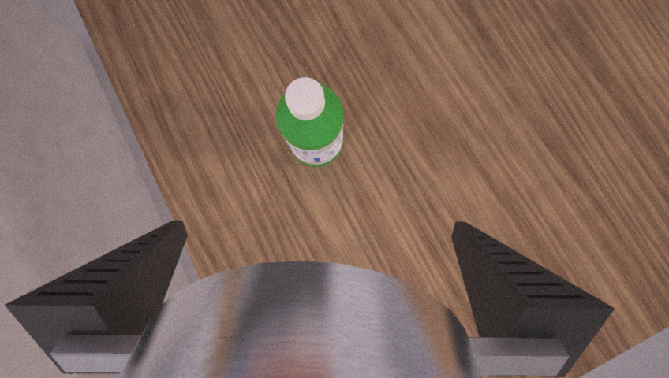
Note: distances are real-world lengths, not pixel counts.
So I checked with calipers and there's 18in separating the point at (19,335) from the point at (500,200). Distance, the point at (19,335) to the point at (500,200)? I get 18in.
